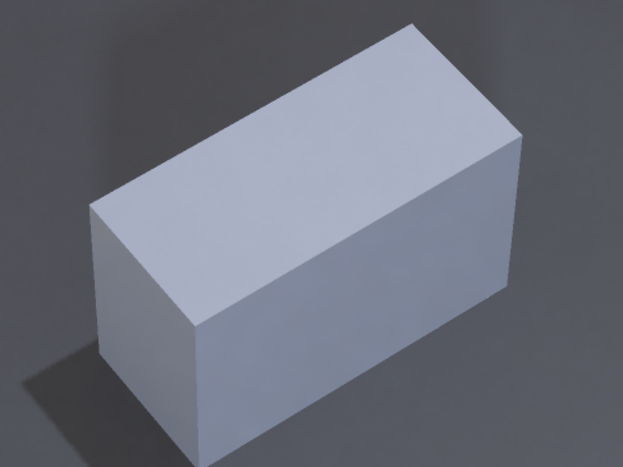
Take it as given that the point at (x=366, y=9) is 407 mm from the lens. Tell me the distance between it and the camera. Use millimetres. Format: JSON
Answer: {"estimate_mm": 407}
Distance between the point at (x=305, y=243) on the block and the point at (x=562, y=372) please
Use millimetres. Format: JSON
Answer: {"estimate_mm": 41}
